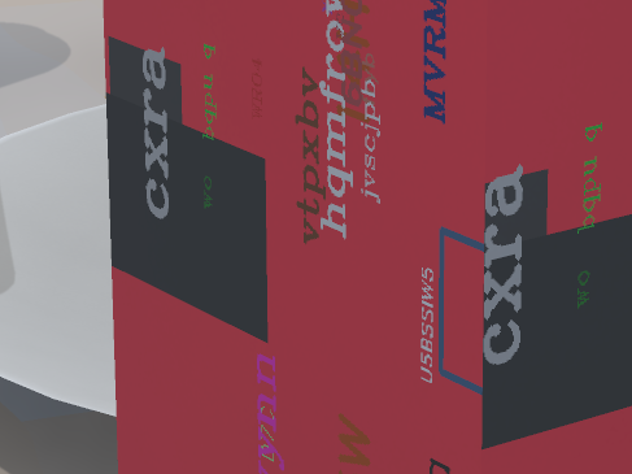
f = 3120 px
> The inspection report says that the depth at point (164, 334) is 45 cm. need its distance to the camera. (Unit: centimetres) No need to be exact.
45 cm
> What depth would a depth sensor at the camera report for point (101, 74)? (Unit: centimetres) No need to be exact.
89 cm
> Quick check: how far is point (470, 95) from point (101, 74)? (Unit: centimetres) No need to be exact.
52 cm
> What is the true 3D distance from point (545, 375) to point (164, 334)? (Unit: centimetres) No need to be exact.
8 cm
